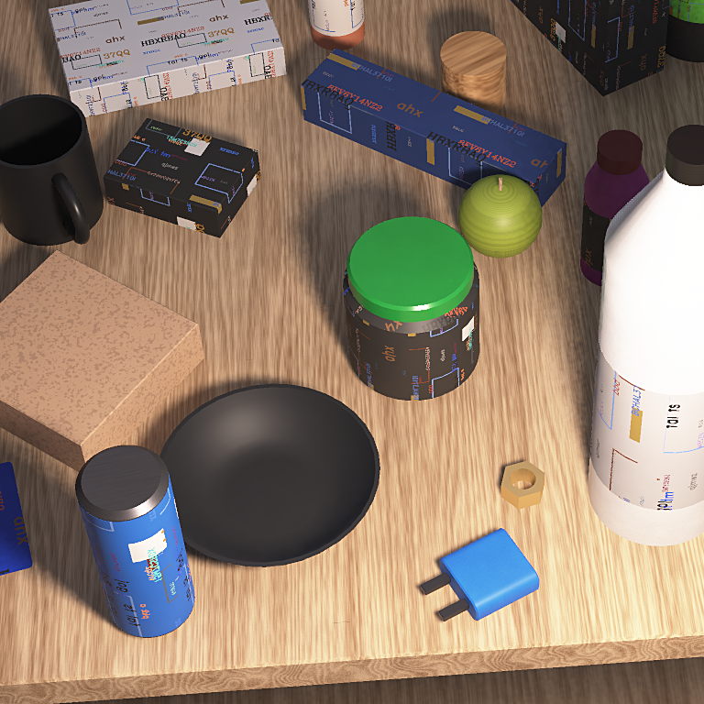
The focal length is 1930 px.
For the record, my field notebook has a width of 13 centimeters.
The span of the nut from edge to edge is 3 centimeters.
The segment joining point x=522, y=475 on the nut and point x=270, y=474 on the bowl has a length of 16 centimeters.
